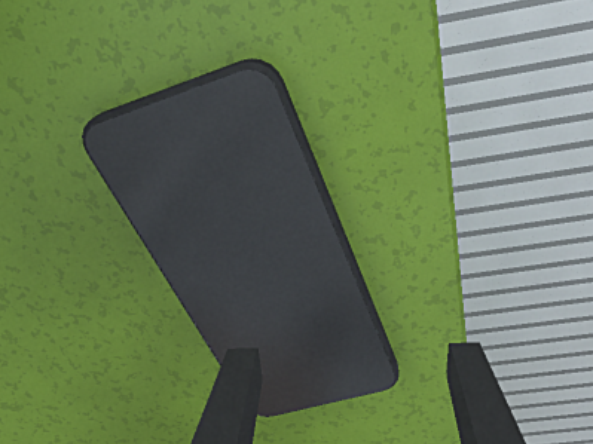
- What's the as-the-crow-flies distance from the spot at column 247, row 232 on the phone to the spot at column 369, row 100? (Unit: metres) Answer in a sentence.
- It's about 0.066 meters.
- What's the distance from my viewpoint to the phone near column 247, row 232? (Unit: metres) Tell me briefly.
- Roughly 0.208 meters from the viewpoint.
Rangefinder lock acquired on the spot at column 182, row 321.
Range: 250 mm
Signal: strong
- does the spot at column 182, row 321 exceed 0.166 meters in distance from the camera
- Yes
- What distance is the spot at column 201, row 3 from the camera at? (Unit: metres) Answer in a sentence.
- That's 0.184 meters.
